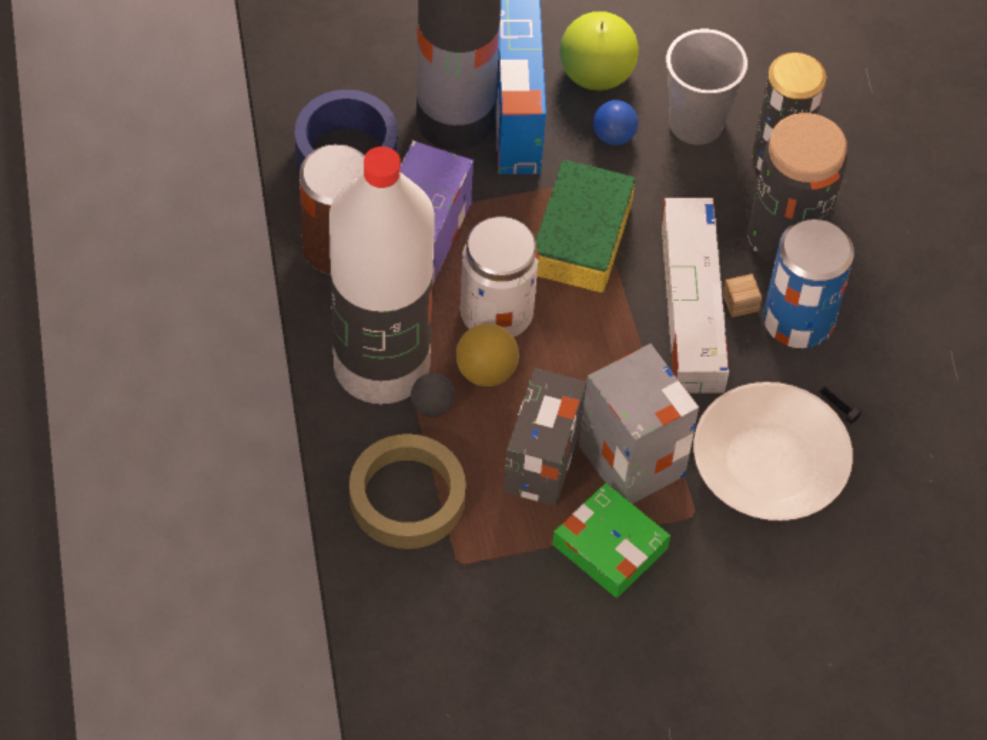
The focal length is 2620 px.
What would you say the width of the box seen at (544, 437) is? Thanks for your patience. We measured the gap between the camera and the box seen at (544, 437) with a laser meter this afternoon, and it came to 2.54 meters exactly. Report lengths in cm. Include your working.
Distance = 254.0 cm (from the question)
Endpoints: (515, 427), (574, 445)
Size in pixels = √((574 - 515)² + (445 - 427)²) = 62 px
Physical size = distance · size in pixels / focal length = 254.0 · 62 / 2620 = 6.0 cm
